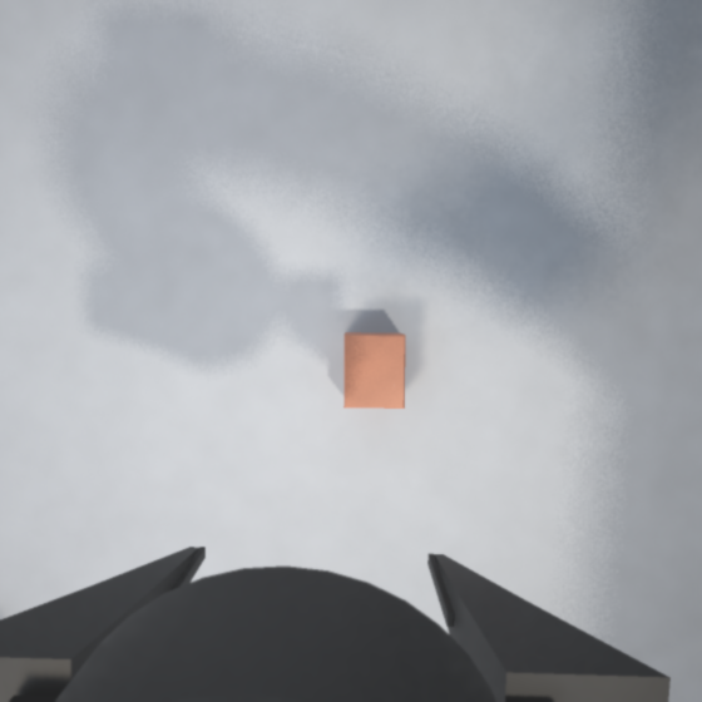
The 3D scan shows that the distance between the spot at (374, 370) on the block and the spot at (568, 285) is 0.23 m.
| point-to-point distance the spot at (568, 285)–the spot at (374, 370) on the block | 0.23 m |
